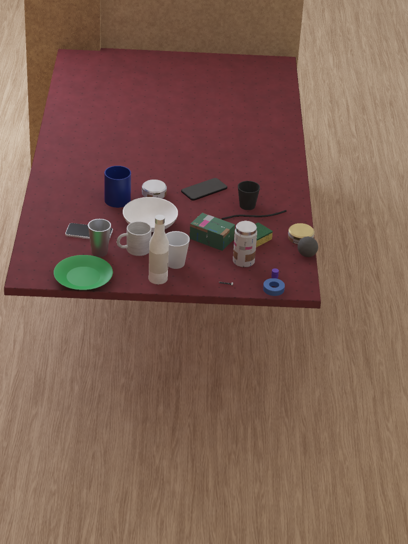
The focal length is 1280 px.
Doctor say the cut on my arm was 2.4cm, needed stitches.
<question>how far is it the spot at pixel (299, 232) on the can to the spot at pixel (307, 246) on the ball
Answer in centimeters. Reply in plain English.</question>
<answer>Approximately 11 cm.</answer>
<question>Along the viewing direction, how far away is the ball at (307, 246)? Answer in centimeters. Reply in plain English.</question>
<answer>About 410 cm.</answer>
